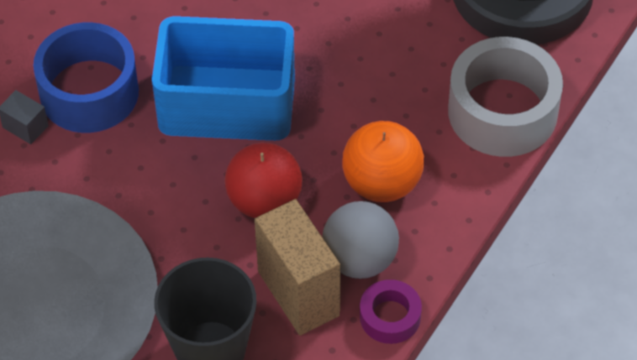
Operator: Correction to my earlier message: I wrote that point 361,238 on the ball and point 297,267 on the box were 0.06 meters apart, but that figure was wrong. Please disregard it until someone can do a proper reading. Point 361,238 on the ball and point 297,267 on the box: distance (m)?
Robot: 0.07 meters
